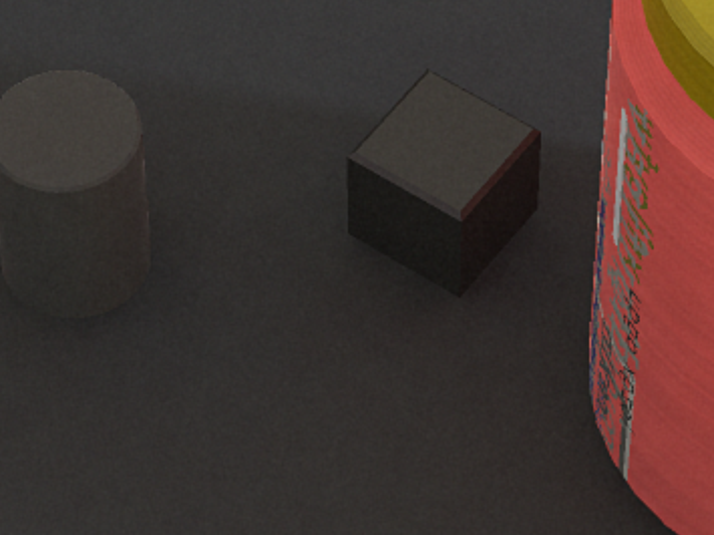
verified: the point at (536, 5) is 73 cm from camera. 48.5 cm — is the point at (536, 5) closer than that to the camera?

No.

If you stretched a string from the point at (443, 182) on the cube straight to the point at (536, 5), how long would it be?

Straight line: 6.4 cm.

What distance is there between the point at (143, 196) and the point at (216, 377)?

It comes to 3.2 cm.

